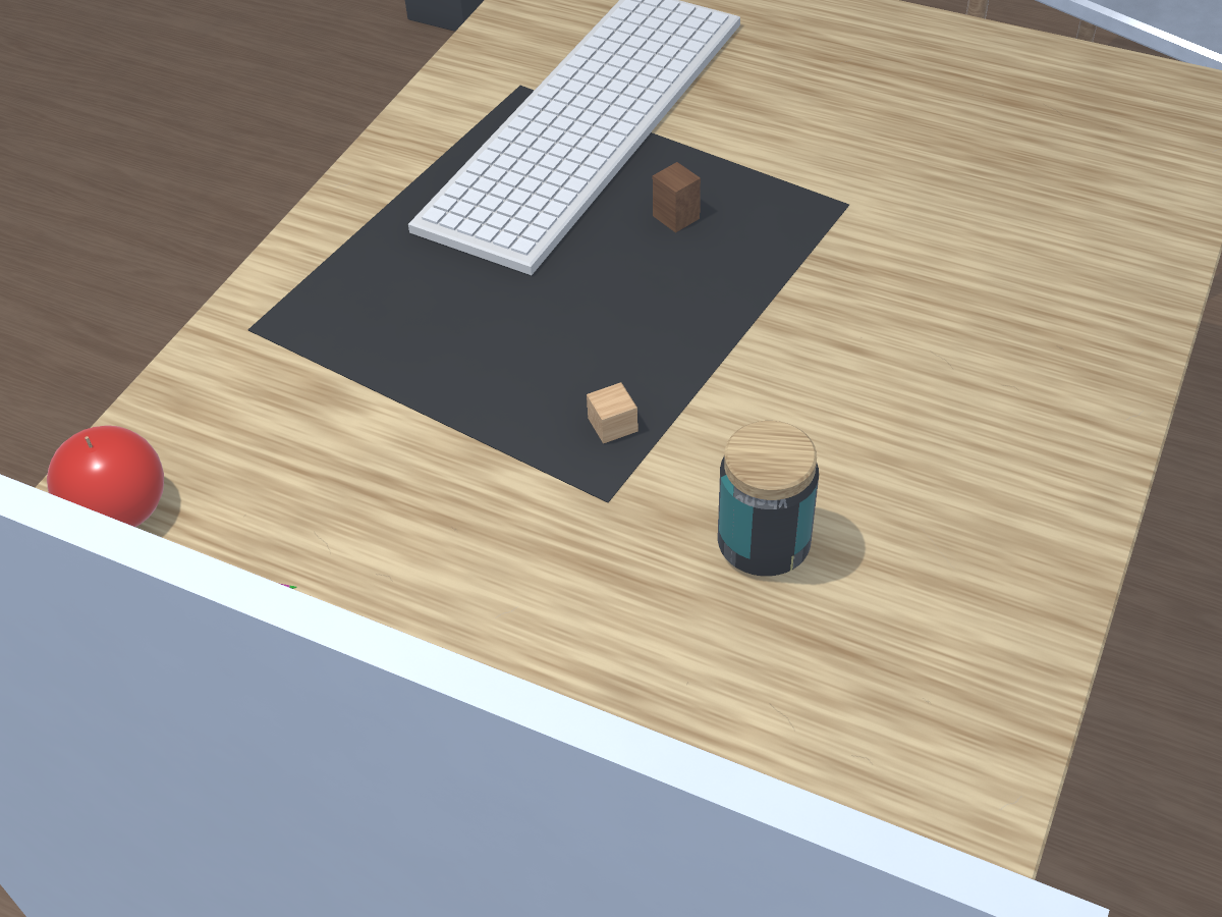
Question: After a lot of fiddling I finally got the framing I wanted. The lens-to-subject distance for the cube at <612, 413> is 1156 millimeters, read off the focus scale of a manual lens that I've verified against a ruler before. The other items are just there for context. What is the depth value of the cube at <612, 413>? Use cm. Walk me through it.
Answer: Distance = 115.6 cm (your figure)
Answer: 115.6 cm
